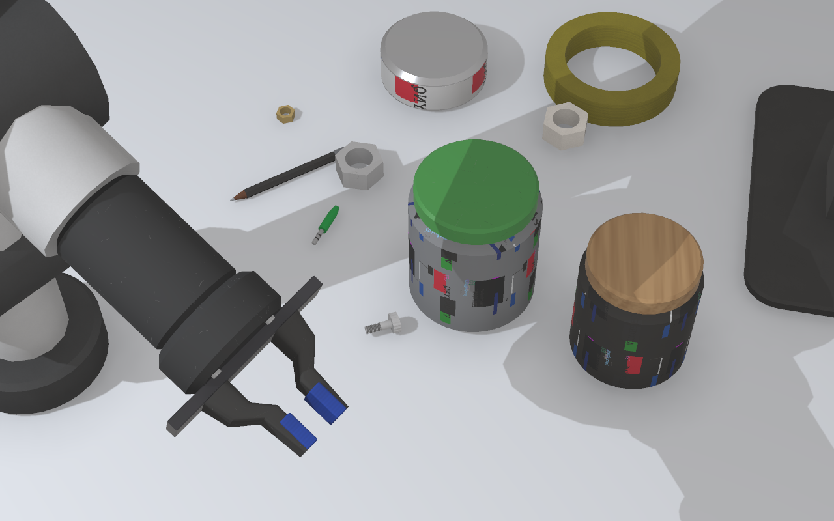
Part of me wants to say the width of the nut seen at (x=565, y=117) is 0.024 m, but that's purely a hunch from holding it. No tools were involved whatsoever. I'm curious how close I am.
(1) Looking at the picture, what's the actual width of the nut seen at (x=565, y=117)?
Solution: 0.032 m
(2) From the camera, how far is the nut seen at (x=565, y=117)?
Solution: 1.069 m
